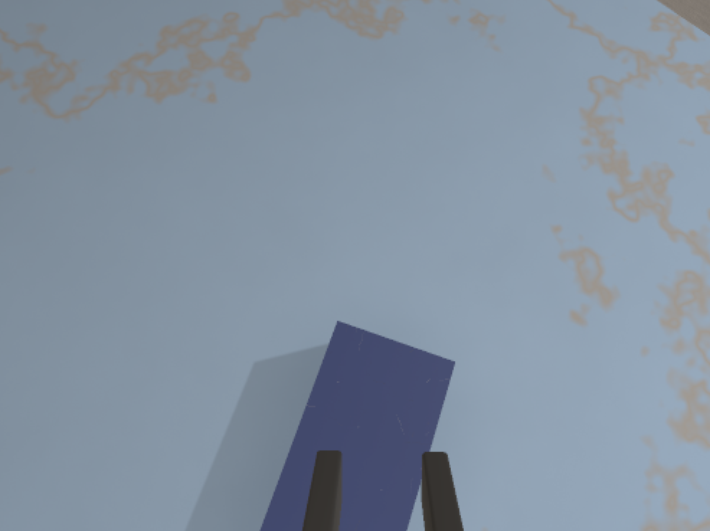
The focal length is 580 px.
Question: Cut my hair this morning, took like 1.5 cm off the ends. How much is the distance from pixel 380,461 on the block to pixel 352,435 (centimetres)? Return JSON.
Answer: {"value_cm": 1.5}

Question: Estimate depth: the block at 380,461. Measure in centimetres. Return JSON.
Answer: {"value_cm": 23.4}

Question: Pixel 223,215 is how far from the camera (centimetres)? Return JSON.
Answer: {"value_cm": 31.5}

